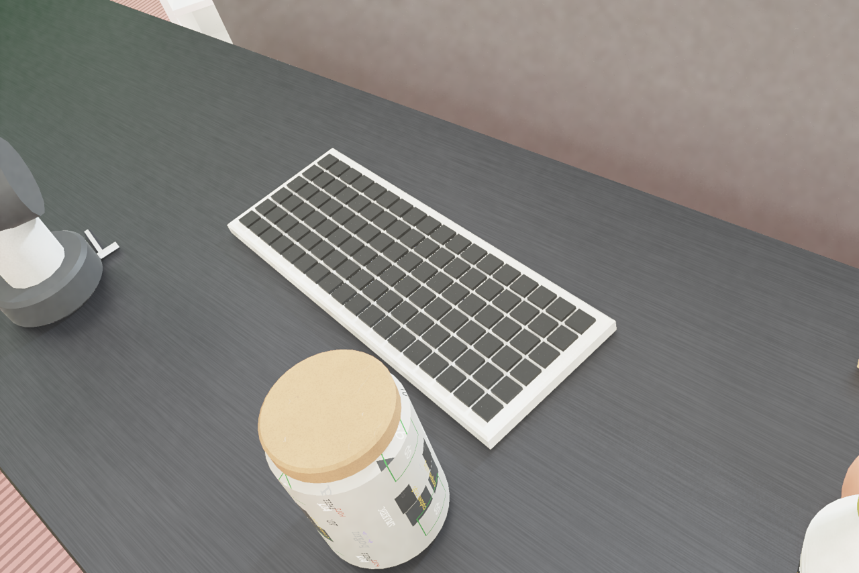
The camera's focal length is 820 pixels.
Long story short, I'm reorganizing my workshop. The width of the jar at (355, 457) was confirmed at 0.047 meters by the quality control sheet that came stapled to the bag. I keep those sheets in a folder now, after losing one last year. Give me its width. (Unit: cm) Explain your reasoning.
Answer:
Physical size = 4.7 cm (your figure)
There's nothing to calculate: the width is 4.7 cm.
